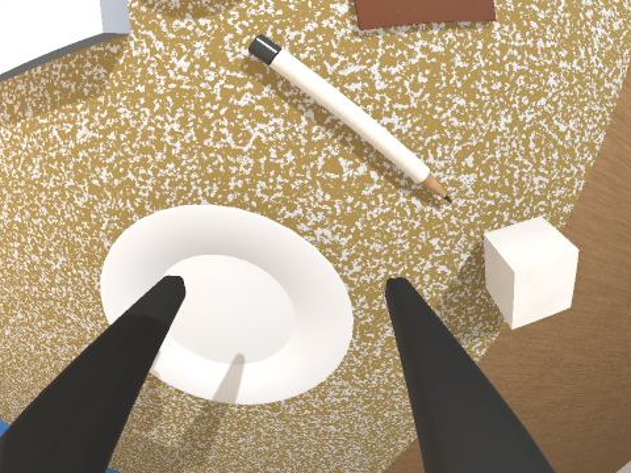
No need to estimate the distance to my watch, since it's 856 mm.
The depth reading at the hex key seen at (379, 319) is 246 mm.
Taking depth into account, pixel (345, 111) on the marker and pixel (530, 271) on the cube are 133 mm apart.
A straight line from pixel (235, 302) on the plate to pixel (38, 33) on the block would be 205 mm long.
